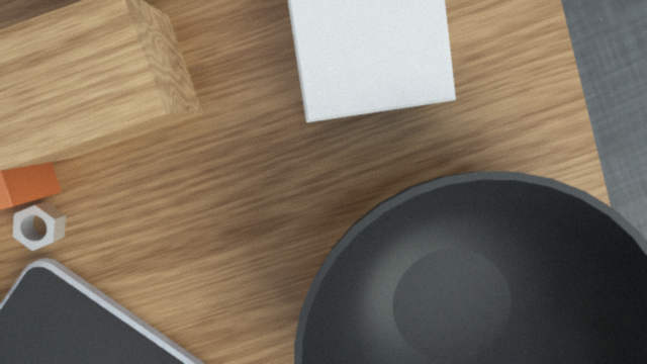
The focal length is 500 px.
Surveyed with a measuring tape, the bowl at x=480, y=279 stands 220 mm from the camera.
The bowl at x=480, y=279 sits 220 mm from the camera.
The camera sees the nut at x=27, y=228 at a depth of 220 mm.
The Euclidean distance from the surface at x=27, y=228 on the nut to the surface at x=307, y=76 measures 142 mm.
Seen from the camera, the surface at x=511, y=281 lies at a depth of 219 mm.
